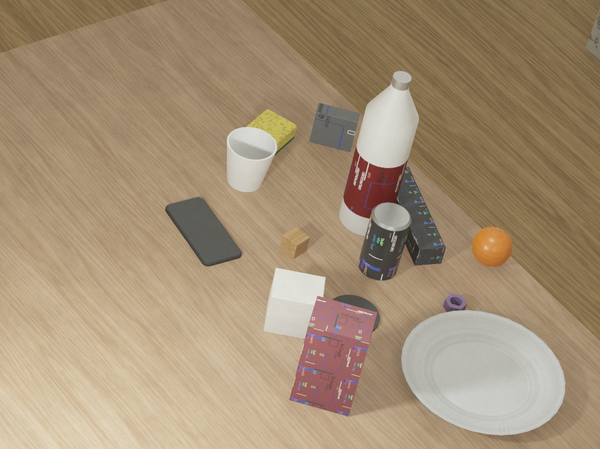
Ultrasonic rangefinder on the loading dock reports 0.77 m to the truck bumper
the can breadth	0.06 m
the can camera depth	3.32 m
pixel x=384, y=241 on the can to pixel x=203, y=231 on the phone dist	0.3 m
